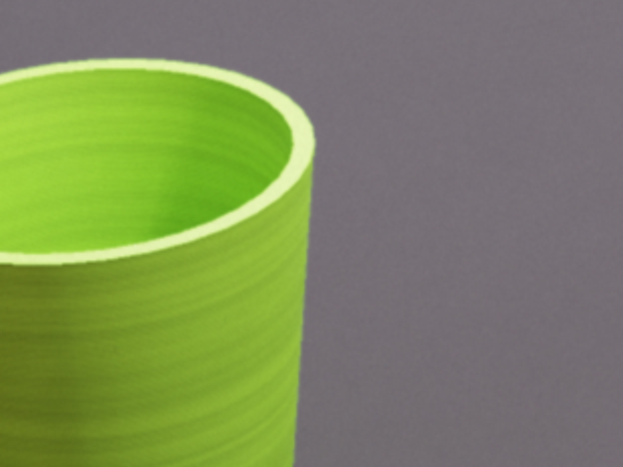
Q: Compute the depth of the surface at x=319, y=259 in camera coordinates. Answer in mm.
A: I'd say 802mm.
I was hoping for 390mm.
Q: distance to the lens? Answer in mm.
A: That's 802mm.
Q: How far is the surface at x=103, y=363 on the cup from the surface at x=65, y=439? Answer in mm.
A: It's about 15mm.
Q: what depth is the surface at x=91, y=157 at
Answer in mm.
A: Maybe 692mm.
